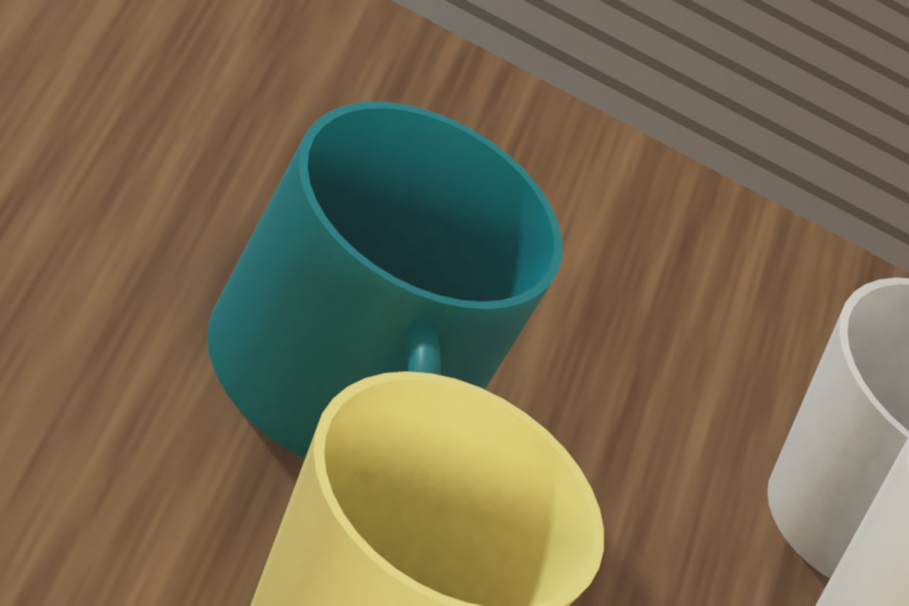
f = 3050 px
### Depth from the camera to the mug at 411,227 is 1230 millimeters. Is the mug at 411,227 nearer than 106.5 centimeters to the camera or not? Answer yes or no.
No.

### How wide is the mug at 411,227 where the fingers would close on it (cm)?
Approx. 10.7 centimeters.

